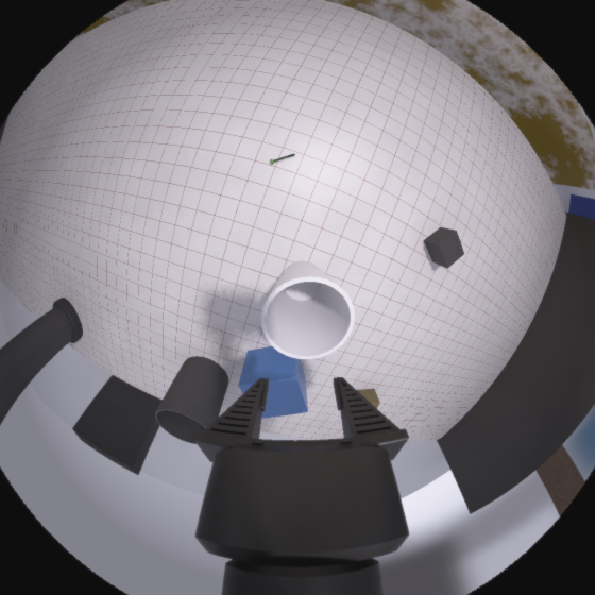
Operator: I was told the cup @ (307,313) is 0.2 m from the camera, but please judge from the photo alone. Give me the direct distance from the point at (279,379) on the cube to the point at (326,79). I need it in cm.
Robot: about 32.4 cm
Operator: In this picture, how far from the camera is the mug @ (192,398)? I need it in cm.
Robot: about 19.9 cm
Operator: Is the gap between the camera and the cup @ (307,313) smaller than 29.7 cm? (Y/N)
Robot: Y
